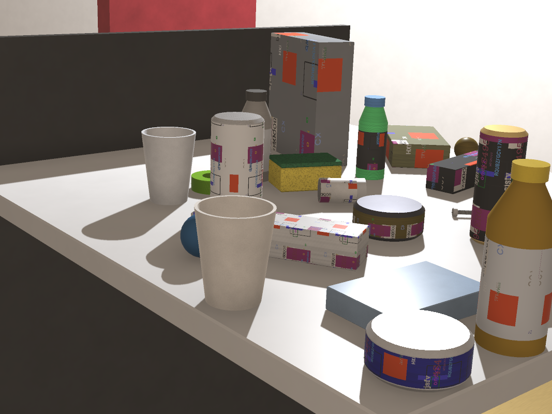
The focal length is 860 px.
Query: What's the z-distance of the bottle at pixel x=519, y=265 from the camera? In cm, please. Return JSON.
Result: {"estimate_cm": 69.4}
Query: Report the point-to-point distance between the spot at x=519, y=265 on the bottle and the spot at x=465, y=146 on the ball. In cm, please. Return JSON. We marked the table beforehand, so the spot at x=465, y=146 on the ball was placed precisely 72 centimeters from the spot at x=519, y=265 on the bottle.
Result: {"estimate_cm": 72}
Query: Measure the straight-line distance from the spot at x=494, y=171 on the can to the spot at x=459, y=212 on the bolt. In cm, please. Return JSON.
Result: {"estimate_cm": 14.3}
